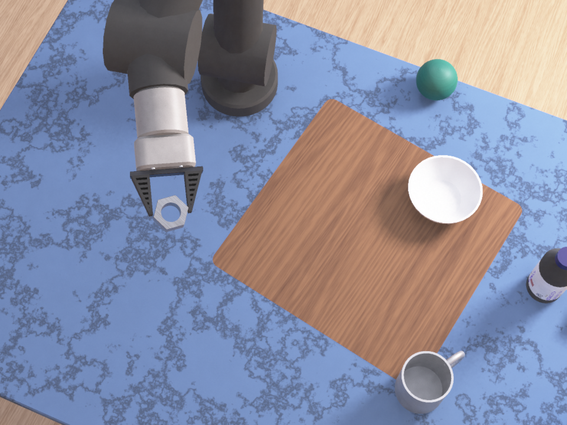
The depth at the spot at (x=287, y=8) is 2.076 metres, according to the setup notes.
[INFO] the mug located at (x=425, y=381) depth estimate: 1.19 metres.
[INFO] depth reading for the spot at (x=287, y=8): 2.076 metres.
